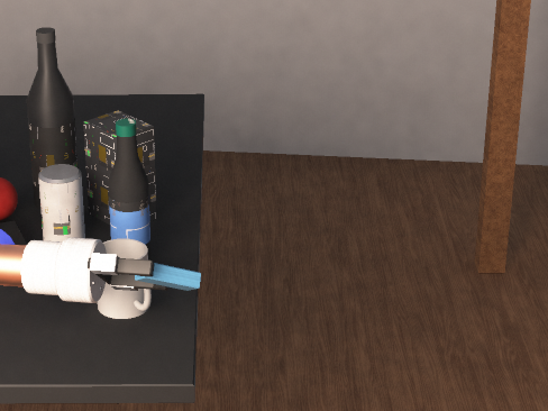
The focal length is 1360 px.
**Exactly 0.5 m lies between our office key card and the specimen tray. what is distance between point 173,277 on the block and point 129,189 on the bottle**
Roughly 0.29 m in a straight line.

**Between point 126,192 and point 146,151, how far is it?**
approx 0.17 m

